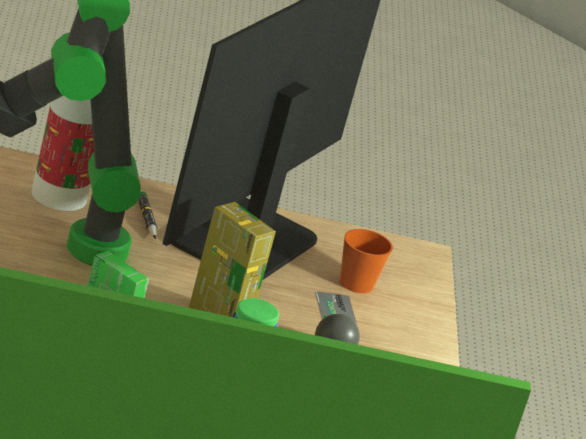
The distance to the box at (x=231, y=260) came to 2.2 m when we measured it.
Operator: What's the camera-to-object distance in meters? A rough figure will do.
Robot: 2.2 m
